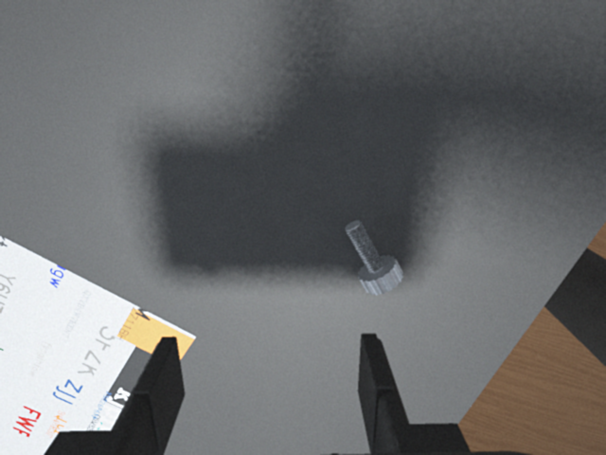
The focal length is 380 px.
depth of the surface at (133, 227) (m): 0.18
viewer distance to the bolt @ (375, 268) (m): 0.17
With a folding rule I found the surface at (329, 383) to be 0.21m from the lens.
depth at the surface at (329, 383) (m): 0.21
